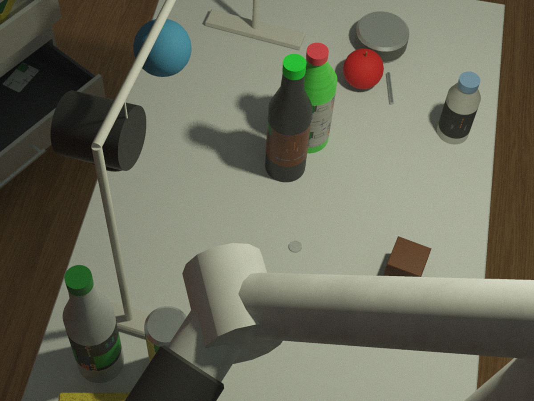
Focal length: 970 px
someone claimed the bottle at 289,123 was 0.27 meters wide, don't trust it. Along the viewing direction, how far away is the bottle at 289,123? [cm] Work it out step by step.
Actual size ≈ 5.8 cm
Opposite edges: (268, 116), (311, 119)
Size in pixels = sqrt((311 - 268)^2 + (119 - 116)^2) = 43 px
Depth = focal length * actual size / size in pixels = 970 * 5.8 / 43 = 130.8 cm
